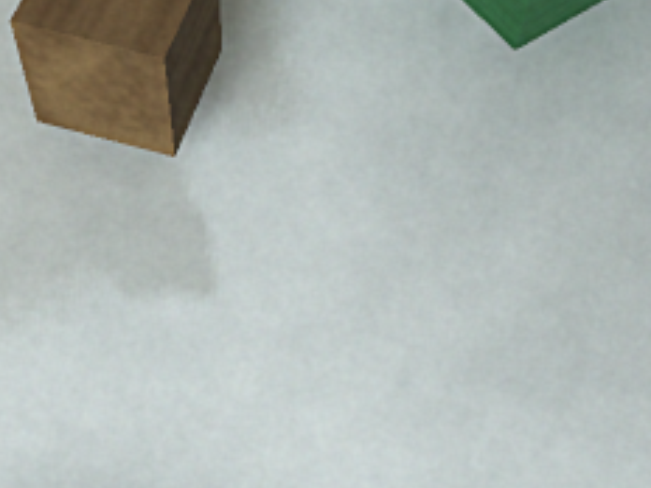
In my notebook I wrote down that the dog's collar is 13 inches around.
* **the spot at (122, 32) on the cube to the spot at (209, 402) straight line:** 2.6 inches
